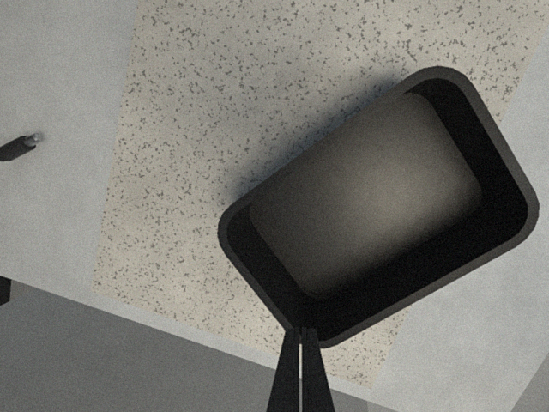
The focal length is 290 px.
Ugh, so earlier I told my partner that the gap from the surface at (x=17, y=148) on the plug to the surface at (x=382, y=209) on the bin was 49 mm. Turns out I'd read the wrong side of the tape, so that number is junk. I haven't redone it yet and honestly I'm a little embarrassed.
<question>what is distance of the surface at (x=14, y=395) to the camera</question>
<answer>About 539 mm</answer>
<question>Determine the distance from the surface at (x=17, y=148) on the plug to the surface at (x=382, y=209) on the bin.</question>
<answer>About 345 mm</answer>
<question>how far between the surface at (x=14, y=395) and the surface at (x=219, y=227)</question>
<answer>About 583 mm</answer>
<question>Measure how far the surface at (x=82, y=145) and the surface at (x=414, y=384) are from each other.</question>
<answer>About 417 mm</answer>
